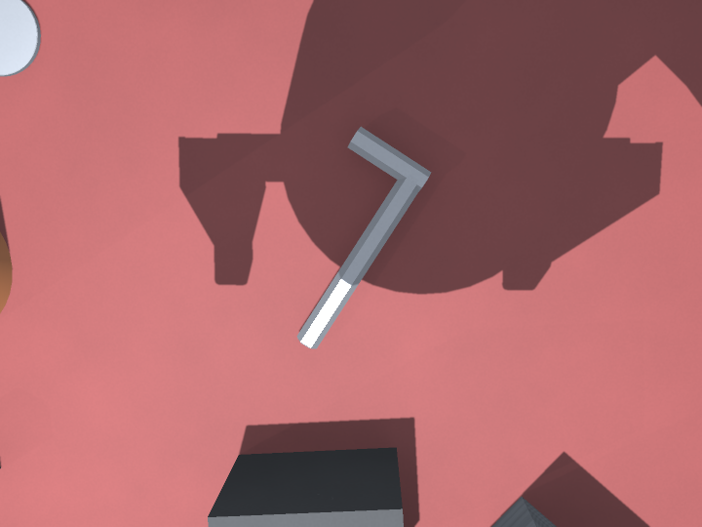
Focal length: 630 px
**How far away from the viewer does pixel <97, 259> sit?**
193 millimetres, roughly.

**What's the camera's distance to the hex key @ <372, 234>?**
The camera is 183 millimetres from the hex key @ <372, 234>.

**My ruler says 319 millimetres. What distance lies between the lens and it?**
That's given as 319 millimetres.

